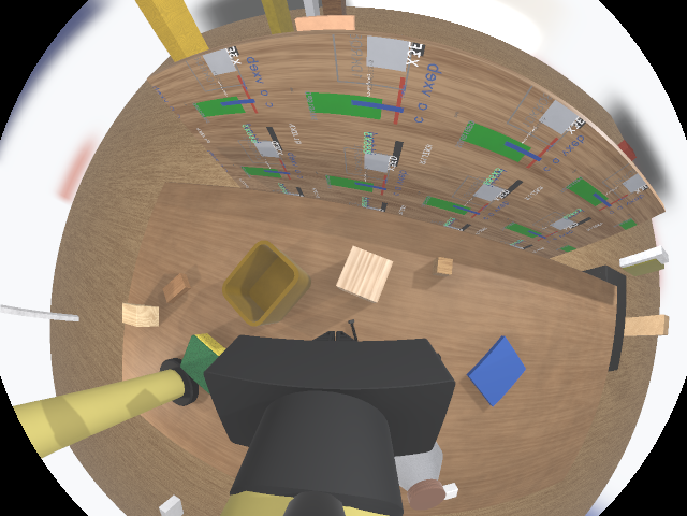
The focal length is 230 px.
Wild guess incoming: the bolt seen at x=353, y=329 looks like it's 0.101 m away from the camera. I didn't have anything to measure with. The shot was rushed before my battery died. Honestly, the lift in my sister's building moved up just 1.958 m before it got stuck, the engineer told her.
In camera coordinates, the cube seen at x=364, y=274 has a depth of 0.266 m.
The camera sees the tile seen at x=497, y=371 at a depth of 0.263 m.
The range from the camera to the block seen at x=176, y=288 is 0.316 m.
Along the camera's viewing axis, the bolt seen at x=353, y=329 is 0.298 m out.
